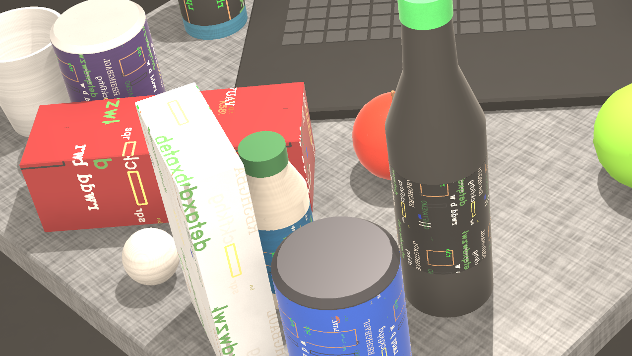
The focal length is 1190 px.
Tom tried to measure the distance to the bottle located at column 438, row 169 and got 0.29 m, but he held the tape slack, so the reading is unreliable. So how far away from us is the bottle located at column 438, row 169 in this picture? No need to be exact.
0.69 m.

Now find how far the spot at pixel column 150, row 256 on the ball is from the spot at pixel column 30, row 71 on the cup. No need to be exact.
0.22 m.

